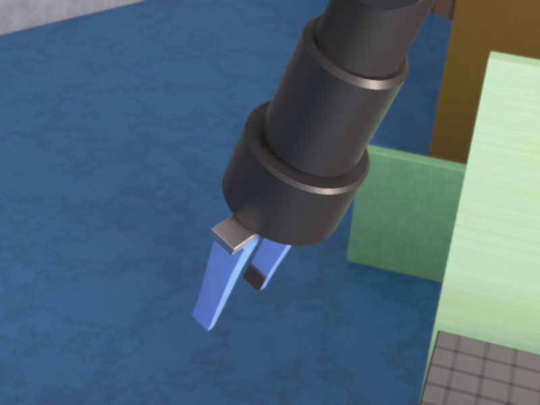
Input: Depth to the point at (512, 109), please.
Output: Somewhere near 40.9 in.
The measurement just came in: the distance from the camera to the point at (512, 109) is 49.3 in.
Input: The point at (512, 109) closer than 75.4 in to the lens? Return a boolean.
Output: True
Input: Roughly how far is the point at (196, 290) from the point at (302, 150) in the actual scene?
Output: 78.2 in
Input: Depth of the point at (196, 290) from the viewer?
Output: 100.7 in from the camera.
